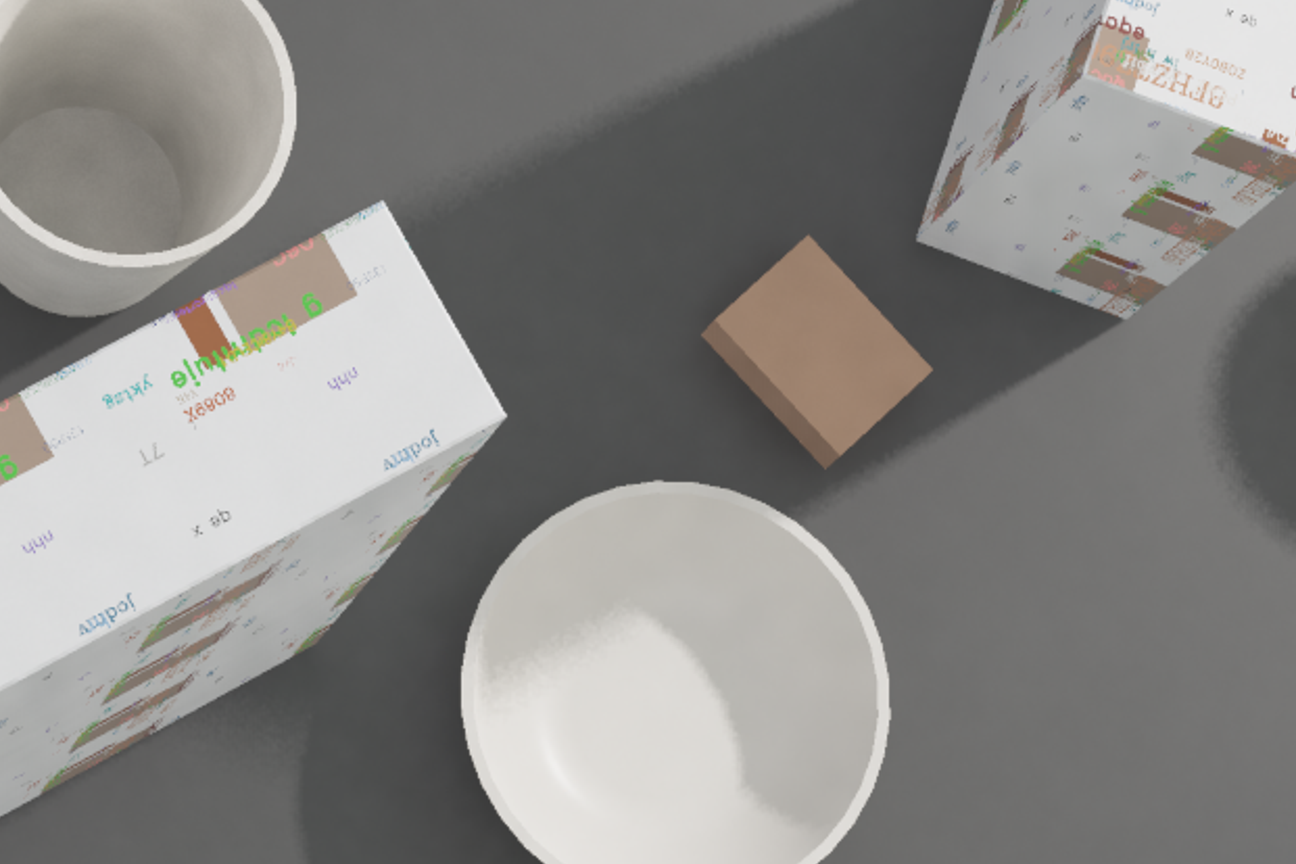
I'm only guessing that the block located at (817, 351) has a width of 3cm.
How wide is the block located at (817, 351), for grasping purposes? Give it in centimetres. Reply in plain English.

About 5cm.

